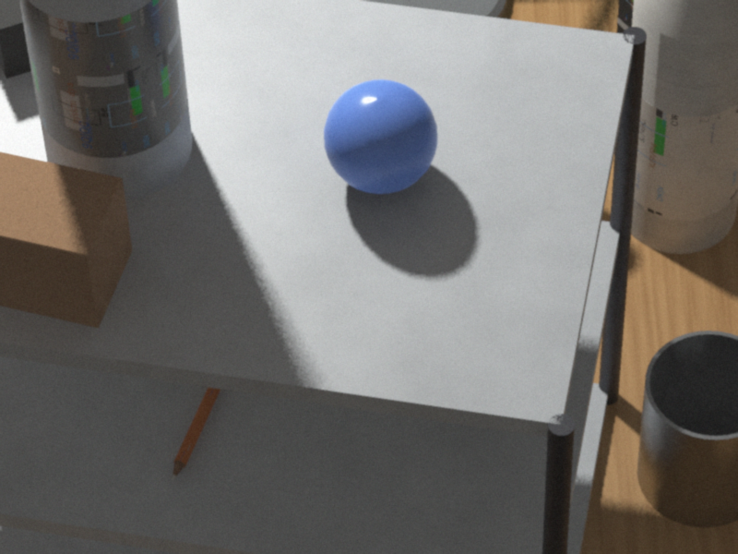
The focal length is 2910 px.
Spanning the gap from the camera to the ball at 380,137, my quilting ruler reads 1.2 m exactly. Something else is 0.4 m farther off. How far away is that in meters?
1.6 m
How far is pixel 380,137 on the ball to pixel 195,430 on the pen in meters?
0.19 m
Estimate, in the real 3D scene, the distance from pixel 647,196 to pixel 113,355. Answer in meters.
0.44 m
